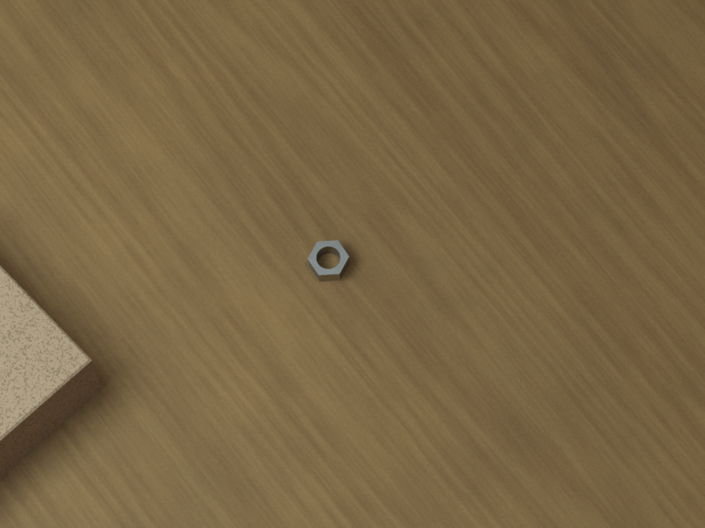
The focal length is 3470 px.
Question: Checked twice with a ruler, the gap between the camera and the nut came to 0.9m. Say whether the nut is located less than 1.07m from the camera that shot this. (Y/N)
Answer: Y

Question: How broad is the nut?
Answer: about 0.01m

